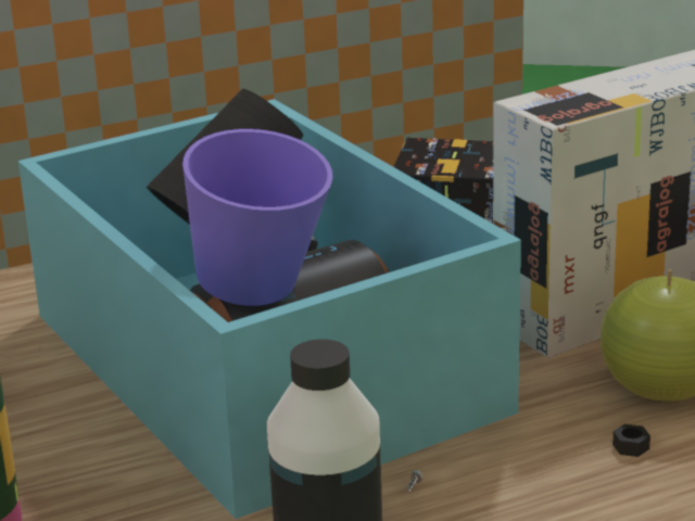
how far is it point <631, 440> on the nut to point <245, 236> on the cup Close to 25.8 cm.
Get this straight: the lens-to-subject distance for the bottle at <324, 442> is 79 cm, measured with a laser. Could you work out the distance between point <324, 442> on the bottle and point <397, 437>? I get 16 cm.
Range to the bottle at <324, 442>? The stated value is 79 cm.
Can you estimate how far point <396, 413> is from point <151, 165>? Straight line: 30 cm.
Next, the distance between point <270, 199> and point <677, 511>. Straight line: 31.1 cm.
